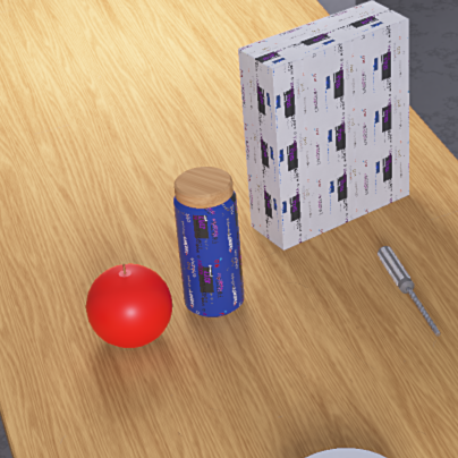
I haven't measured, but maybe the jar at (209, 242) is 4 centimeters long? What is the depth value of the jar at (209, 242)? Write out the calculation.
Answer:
Actual size ≈ 14.9 cm
Edges: (202, 166), (214, 317)
Size in pixels = sqrt((214 - 202)^2 + (317 - 166)^2) = 151 px
Focal length ≈ 1490 px
Distance from the camera = focal length * actual size / size in pixels = 1490 * 14.9 / 151 = 147.0 cm
